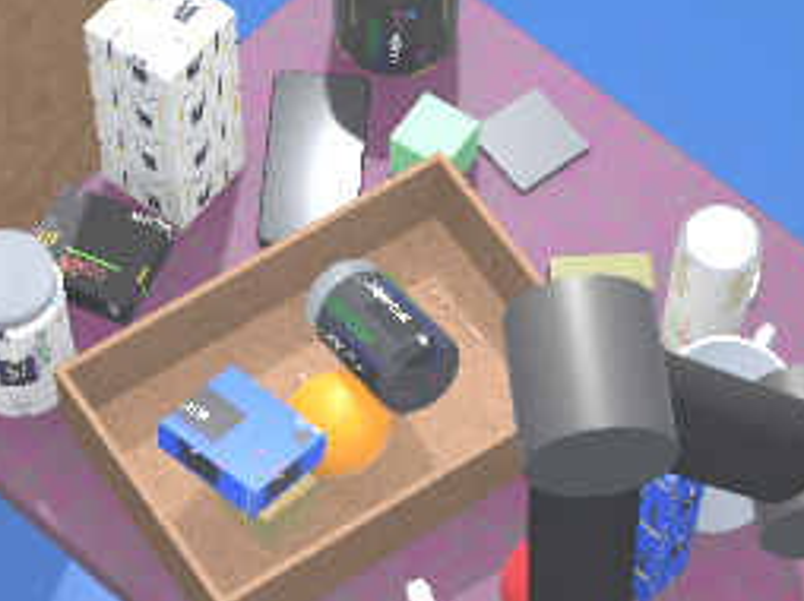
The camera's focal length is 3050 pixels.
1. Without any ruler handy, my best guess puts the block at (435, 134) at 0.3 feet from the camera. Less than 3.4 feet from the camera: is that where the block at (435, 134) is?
Nope.
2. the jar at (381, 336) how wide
Roughly 0.2 feet.
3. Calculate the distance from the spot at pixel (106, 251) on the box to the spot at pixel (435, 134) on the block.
About 0.8 feet apart.
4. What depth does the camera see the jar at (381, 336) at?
About 6.3 feet.
